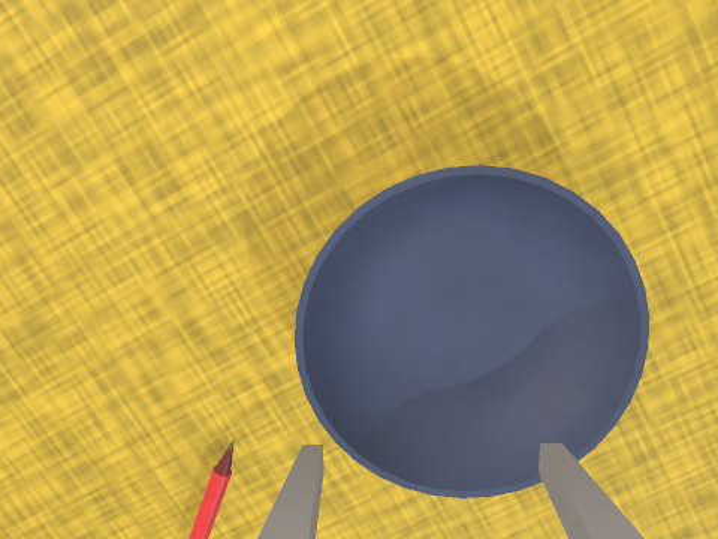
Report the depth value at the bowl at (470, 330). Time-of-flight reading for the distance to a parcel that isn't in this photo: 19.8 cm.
25 cm
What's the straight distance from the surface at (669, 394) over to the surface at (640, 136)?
10.8 cm
